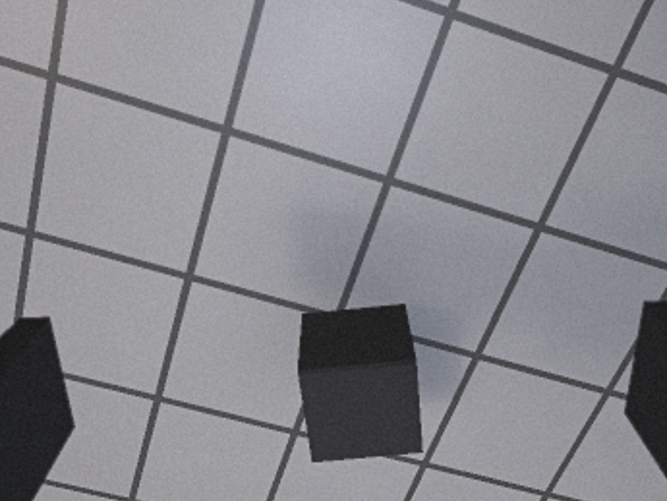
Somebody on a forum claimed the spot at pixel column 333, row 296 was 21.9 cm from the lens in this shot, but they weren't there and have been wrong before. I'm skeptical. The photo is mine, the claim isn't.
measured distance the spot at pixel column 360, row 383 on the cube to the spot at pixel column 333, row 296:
3.3 cm
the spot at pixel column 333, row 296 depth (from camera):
19.6 cm
